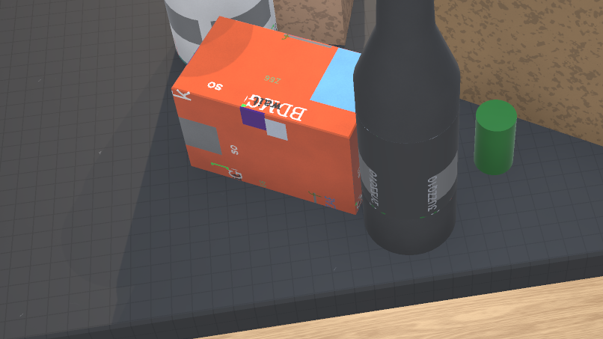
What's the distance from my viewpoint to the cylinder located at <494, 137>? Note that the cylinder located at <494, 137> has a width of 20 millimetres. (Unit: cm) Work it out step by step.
Actual span = 2.0 cm (from the question)
Edges: (475, 136), (514, 138)
Span in pixels = √((514 − 475)² + (138 − 136)²) = 39 px
Focal length ≈ 1140 px
Distance = focal length × actual span ÷ span in pixels = 1140 × 2.0 ÷ 39 = 58.5 cm
